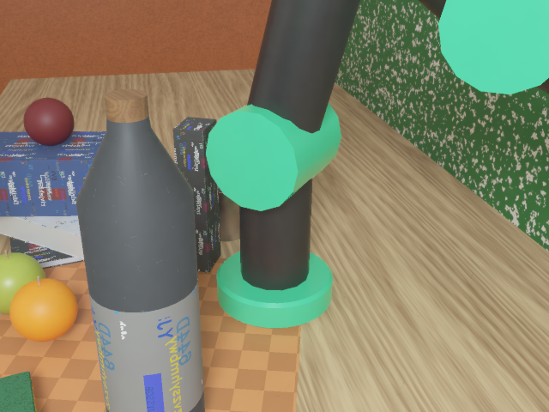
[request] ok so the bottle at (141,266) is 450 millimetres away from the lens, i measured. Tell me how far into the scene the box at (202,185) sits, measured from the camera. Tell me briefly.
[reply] 759 millimetres from the camera.
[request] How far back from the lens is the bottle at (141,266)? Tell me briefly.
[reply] The depth is 450 millimetres.
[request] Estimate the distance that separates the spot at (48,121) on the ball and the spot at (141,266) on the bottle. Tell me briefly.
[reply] 461 millimetres
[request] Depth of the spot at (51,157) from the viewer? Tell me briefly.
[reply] The camera is 829 millimetres from the spot at (51,157).
